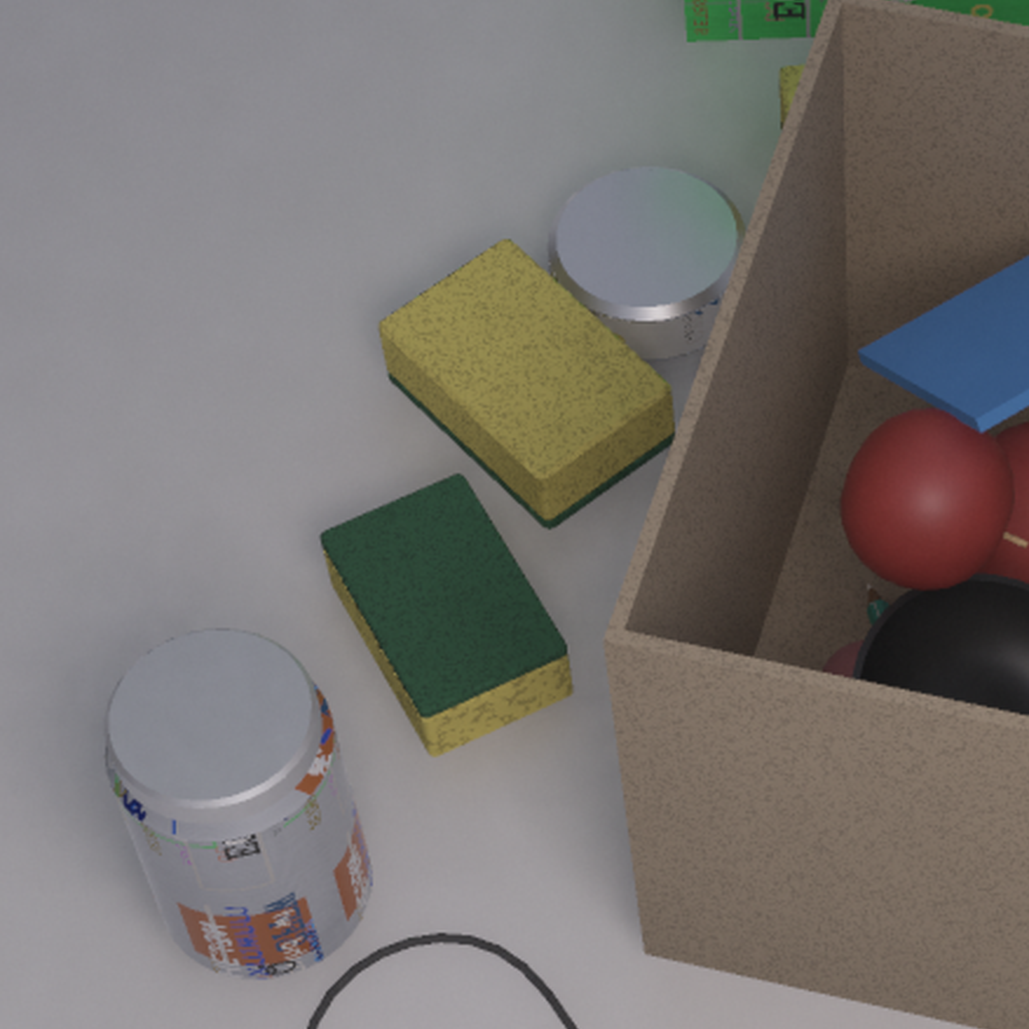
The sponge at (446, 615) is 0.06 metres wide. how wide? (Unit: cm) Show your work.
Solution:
Real size ~ 6.0 cm (from the question)
Answer: 6.0 cm
